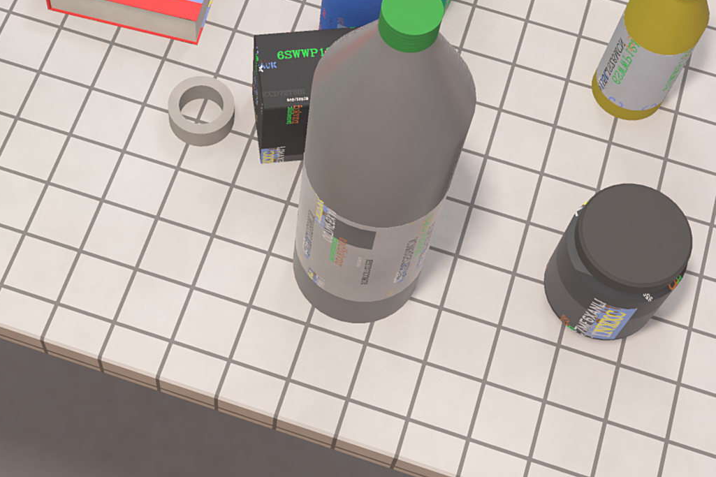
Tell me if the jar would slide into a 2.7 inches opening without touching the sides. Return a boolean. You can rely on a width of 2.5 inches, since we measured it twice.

true

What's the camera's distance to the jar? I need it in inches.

27.2

